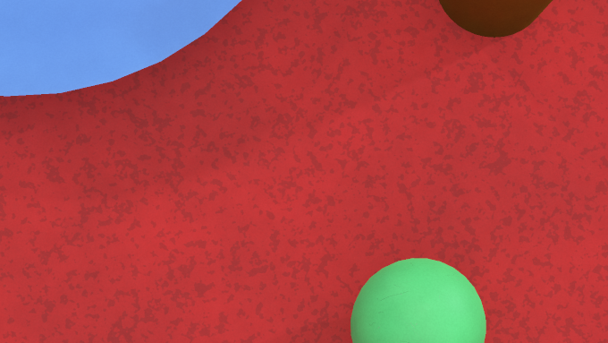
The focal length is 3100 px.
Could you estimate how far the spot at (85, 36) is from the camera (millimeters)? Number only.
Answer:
1255
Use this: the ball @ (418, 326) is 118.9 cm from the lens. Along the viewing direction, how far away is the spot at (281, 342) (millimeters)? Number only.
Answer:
1236
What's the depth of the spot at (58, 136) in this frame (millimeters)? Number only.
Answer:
1255
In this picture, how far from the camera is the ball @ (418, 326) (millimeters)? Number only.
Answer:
1189
